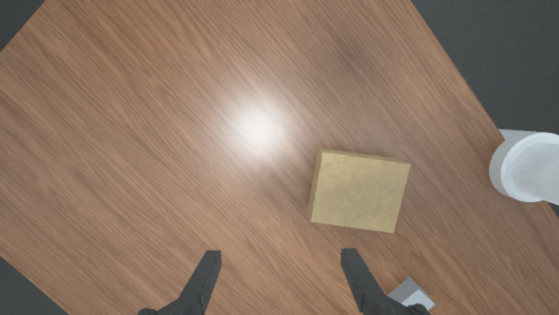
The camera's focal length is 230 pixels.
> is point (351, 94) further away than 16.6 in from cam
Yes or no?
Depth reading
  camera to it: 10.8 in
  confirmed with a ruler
No
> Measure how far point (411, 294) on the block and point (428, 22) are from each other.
35.2 in
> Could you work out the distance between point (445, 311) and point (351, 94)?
13.1 in
